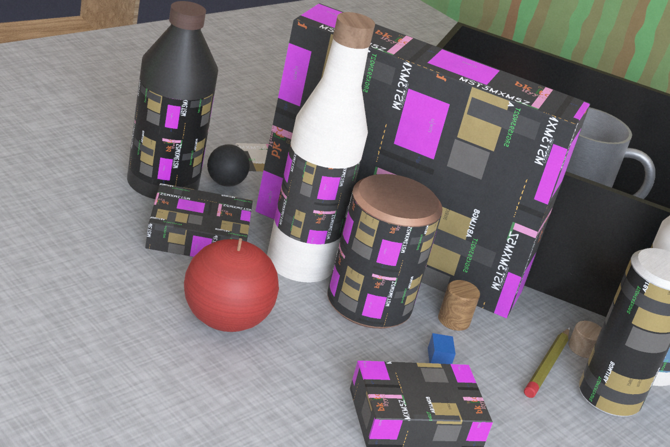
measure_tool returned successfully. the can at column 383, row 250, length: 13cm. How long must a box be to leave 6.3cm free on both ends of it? It works out to 25.6cm.
